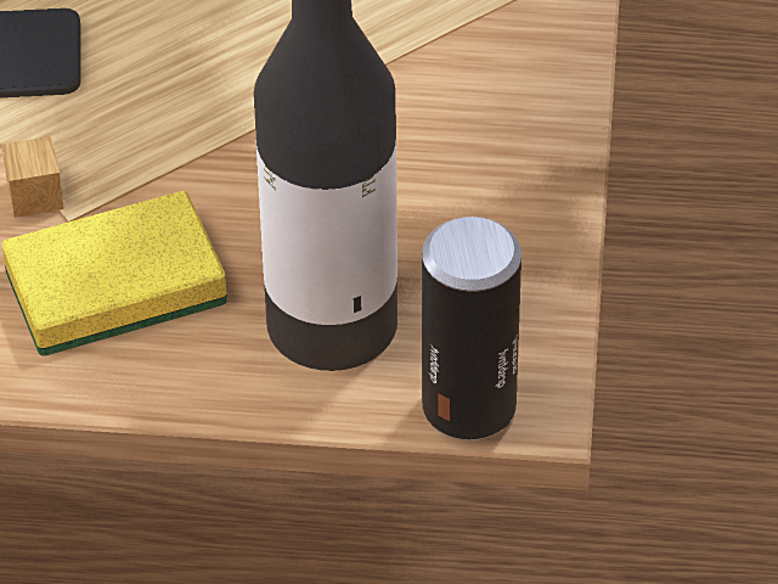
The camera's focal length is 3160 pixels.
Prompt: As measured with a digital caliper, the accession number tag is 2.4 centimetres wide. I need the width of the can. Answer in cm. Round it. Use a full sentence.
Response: The can has a width of 5 centimetres.

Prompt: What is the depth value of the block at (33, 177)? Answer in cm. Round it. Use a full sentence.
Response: The block at (33, 177) has a depth from the camera of 186 centimetres.

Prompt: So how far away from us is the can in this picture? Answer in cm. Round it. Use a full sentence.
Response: The distance from the camera to the can is 169 centimetres.

